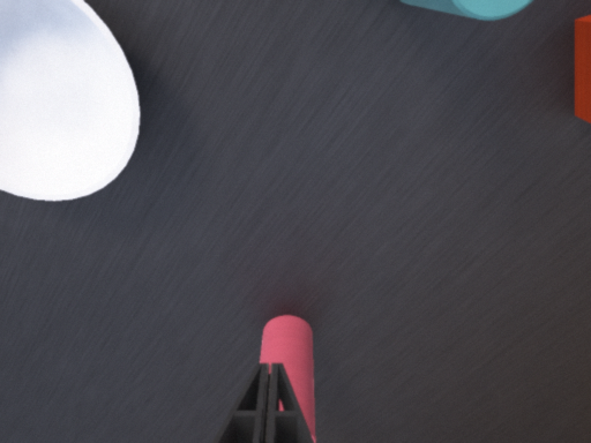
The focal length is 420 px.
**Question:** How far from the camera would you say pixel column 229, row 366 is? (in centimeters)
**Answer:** ~29.6 centimetres.

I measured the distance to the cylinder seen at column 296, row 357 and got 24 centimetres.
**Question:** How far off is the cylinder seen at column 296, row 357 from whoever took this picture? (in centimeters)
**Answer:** 24 centimetres.

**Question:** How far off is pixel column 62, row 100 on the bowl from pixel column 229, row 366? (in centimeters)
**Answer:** ~19.3 centimetres.

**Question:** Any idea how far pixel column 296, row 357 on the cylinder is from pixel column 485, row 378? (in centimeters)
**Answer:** ~14.7 centimetres.

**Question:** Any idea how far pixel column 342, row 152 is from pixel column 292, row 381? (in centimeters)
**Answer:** ~12.3 centimetres.

